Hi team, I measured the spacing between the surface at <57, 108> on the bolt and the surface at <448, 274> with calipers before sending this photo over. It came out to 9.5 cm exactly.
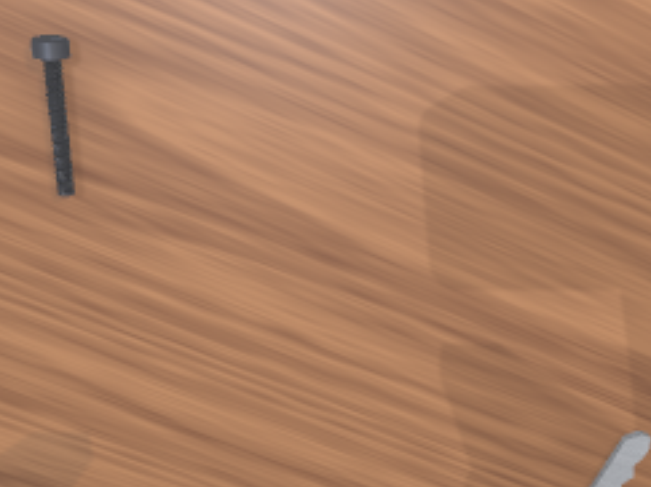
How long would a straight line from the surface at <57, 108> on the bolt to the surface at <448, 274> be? I'll go with the given 9.5 cm.
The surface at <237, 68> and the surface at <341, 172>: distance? 3.2 cm
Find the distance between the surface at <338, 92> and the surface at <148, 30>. Straight line: 4.2 cm.
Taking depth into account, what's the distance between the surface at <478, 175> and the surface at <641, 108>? Straight line: 3.7 cm.
